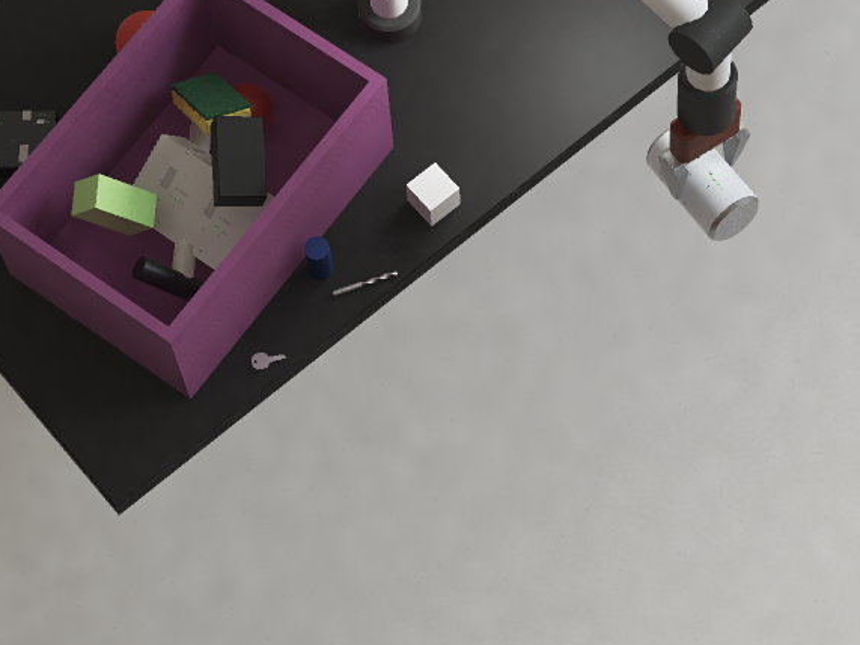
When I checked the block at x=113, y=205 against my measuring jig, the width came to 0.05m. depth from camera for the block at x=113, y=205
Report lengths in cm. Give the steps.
Actual size ~ 5.0 cm (from the question)
Edge pixels: (106, 226), (121, 183)
Apparent size = sqrt((121 - 106)**2 + (226 - 183)**2) = 46 px
Focal length ~ 2400 px
Depth = focal length * actual size / apparent size = 2400 * 5.0 / 46 = 260.9 cm
